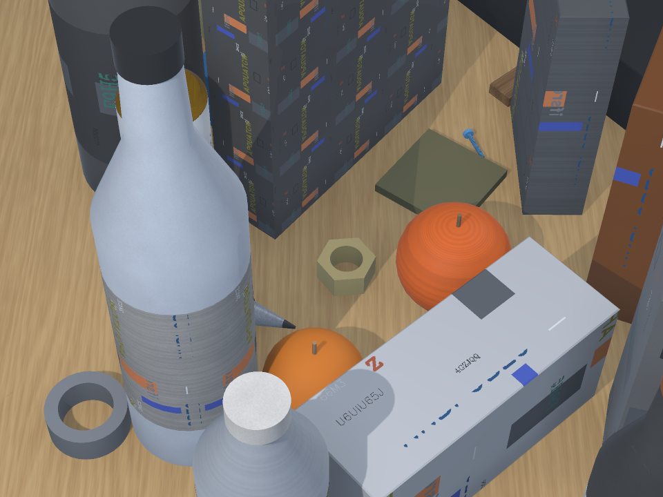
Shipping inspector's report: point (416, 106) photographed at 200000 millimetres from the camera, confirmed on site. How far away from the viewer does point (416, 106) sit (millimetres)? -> It looks closer to 956 millimetres, so I'd double-check that 200000 millimetres.
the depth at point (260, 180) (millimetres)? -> 845 millimetres.
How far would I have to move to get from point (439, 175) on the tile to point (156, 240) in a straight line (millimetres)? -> 324 millimetres.
